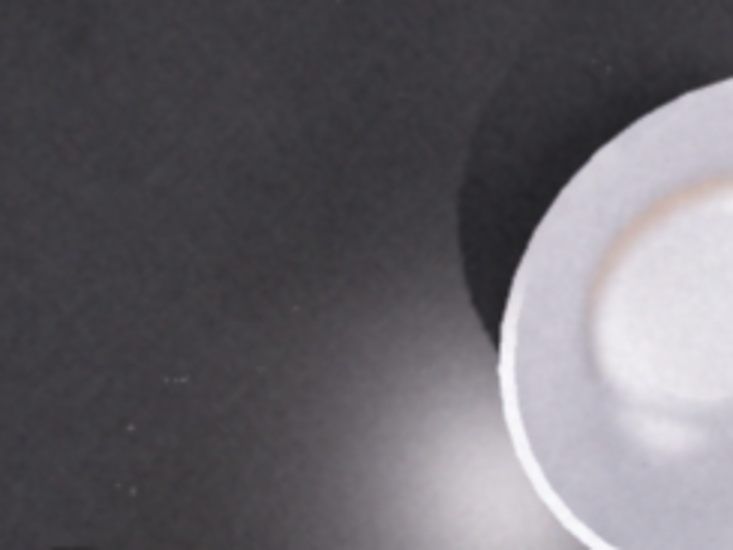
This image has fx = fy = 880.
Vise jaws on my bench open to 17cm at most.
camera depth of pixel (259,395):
26cm
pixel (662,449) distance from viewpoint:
25cm
